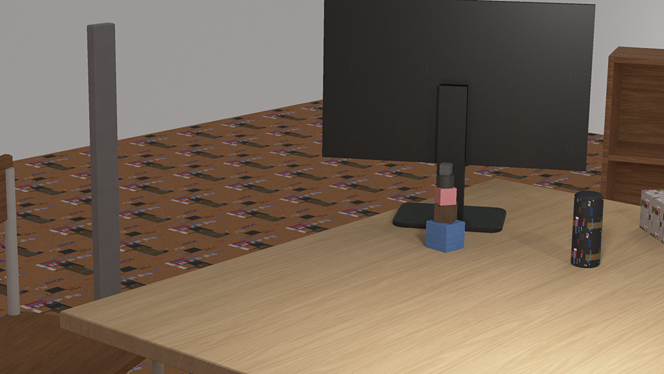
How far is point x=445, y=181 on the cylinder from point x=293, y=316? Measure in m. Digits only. 0.5
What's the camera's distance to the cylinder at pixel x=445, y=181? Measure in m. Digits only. 2.67
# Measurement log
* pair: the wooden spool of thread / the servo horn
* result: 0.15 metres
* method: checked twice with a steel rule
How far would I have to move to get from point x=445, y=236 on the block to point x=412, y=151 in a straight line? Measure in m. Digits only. 0.28
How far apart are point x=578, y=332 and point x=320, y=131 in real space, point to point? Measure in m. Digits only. 5.69
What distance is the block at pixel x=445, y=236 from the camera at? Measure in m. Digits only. 2.67
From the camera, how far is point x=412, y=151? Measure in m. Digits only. 2.89
